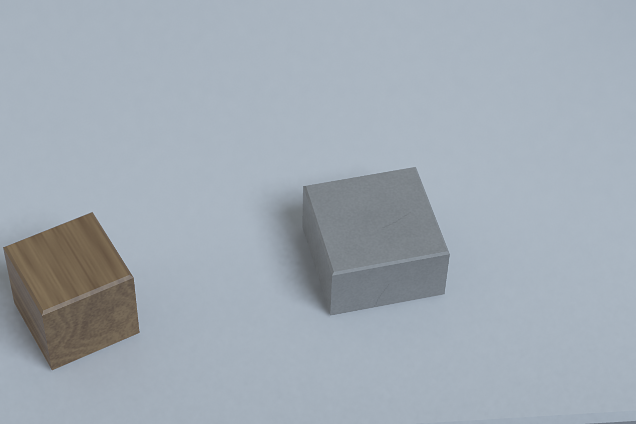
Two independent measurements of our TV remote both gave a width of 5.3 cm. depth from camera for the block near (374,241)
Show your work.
Real size ≈ 3.9 cm
Edge pixels: (310, 252), (439, 227)
Apparent size = √((439 − 310)² + (252 − 227)²) = 131 px
Focal length ≈ 1600 px
Distance from the camera = focal length × real size / apparent size = 1600 × 3.9 / 131 = 47.6 cm
